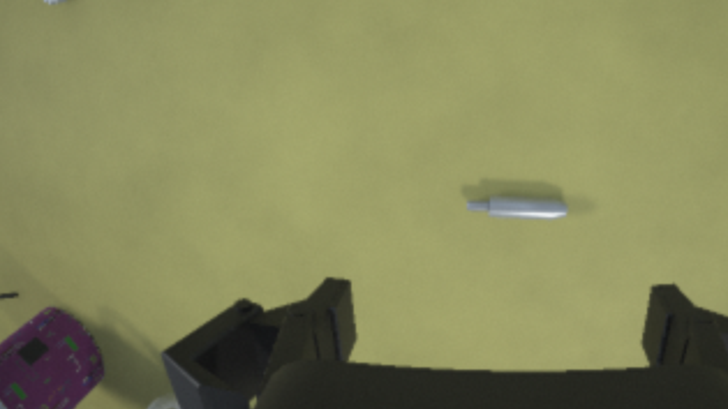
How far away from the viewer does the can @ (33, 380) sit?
Approx. 317 mm
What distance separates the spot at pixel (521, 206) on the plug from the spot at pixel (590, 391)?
Approx. 180 mm
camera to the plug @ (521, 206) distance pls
Approx. 241 mm
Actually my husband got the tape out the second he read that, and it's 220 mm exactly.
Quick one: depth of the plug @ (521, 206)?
220 mm
